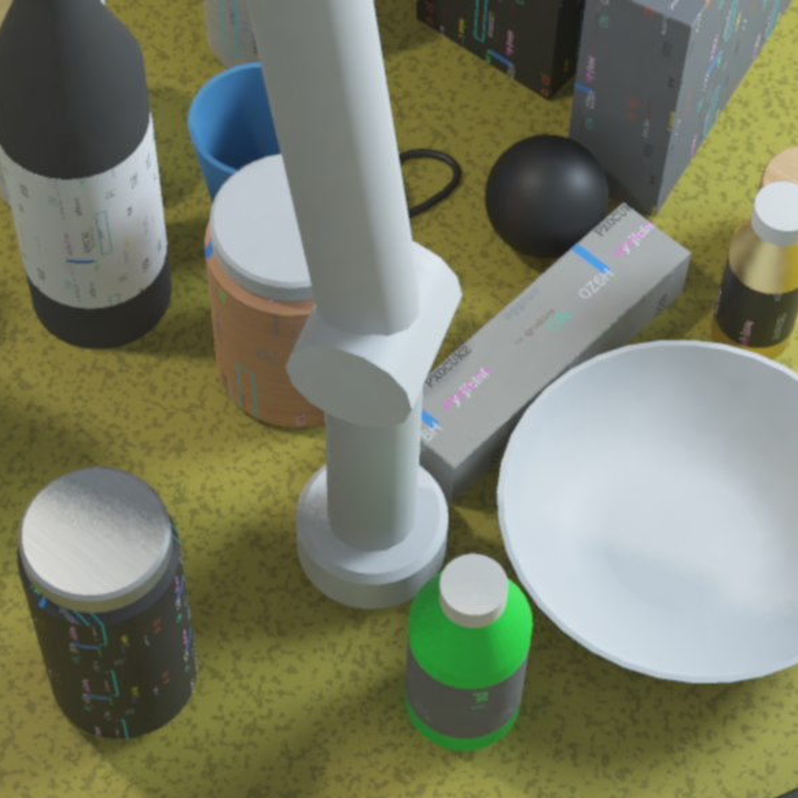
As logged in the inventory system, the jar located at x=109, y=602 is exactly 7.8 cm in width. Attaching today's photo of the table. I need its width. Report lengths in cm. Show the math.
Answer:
Actual size ~ 7.8 cm (given)
No estimate is needed, so the answer is 7.8 cm.
